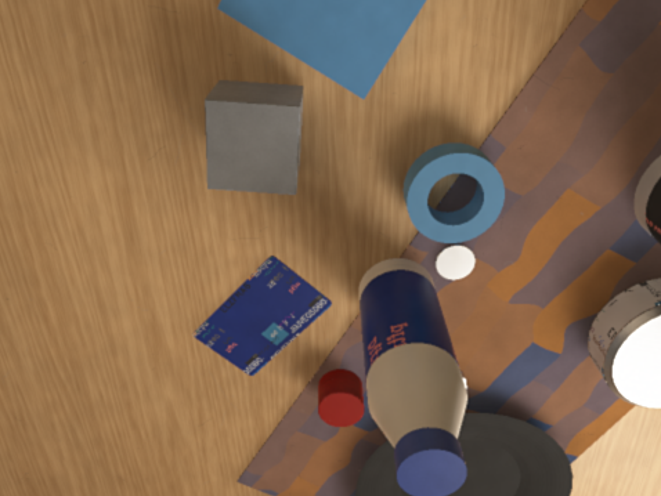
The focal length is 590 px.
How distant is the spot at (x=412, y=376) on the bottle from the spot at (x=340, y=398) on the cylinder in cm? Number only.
13
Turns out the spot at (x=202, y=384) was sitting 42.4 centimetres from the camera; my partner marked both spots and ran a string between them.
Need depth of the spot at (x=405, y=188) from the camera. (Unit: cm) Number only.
34.4
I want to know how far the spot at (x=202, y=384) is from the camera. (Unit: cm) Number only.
42.4
